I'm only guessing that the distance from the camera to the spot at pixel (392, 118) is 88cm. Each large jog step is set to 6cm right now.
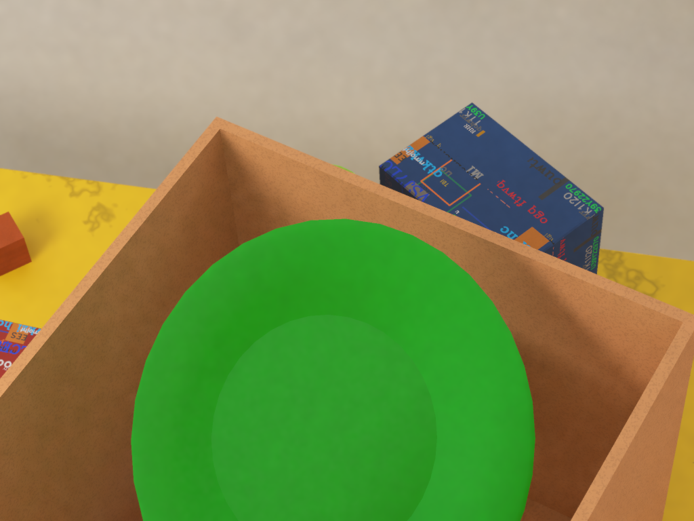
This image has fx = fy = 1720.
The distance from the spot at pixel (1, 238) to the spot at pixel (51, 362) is 29.5cm.
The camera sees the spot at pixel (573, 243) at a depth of 87.4cm.
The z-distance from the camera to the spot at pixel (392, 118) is 128.4cm.
